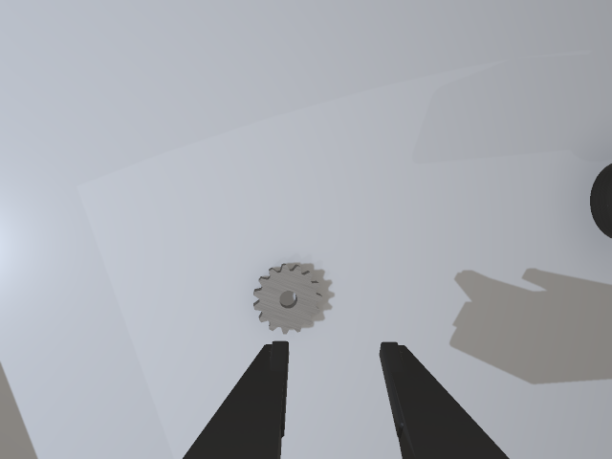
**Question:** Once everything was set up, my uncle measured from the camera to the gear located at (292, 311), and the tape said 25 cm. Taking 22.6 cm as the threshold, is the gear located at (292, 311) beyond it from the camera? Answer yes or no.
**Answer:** yes

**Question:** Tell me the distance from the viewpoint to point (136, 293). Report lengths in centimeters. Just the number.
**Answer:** 24.2

